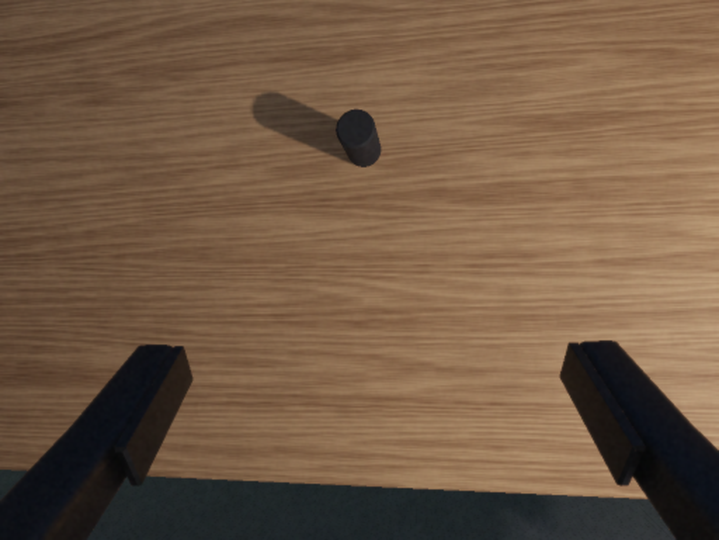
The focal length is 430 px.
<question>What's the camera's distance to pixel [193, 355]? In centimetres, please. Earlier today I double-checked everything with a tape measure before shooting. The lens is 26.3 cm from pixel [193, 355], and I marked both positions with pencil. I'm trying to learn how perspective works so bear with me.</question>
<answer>26.3 cm</answer>
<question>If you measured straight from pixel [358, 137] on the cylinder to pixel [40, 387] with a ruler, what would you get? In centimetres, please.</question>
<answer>25.4 cm</answer>
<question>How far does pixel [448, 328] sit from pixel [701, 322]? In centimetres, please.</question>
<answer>12.9 cm</answer>
